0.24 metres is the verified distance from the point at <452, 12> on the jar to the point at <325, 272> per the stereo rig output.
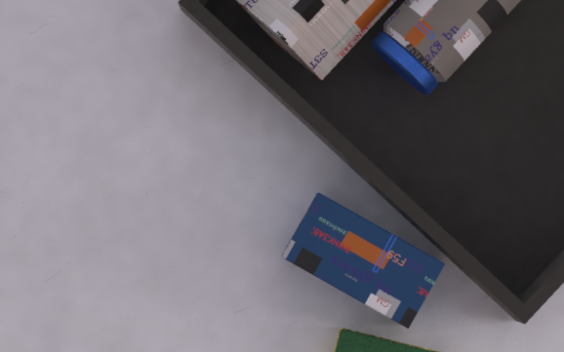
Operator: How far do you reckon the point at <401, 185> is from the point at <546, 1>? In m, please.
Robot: Straight line: 0.2 metres.
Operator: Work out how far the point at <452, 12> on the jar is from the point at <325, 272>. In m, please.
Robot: No need to estimate: it's 0.24 metres.
